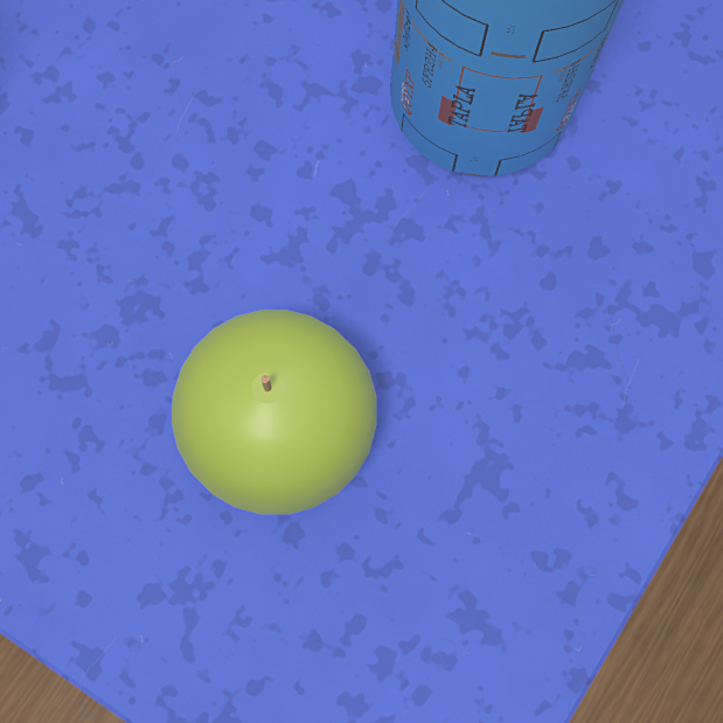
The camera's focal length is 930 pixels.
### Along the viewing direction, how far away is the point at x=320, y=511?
34.5cm

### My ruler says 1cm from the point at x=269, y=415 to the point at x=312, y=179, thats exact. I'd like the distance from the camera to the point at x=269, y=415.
28.9cm

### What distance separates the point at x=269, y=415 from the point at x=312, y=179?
That 1cm doesn't fit this picture. I'd estimate 13.1cm.

